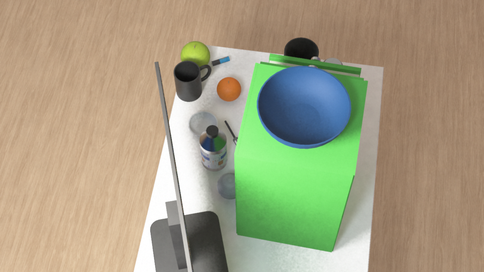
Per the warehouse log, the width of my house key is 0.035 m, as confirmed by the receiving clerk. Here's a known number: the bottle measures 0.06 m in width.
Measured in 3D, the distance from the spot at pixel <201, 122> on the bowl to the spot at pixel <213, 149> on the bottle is 0.17 m.
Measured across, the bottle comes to 0.06 m.
